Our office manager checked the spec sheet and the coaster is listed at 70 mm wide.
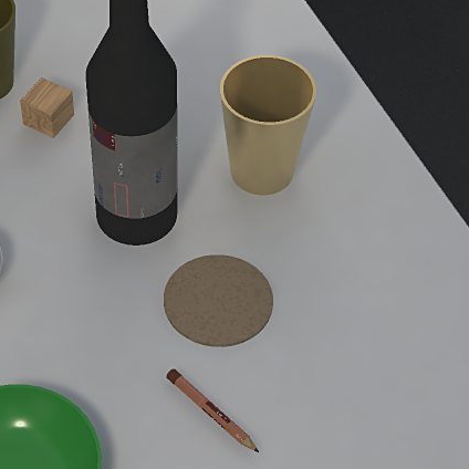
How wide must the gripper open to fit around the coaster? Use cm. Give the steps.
Actual size: about 7.0 cm (from the question)
Answer: 7.0 cm
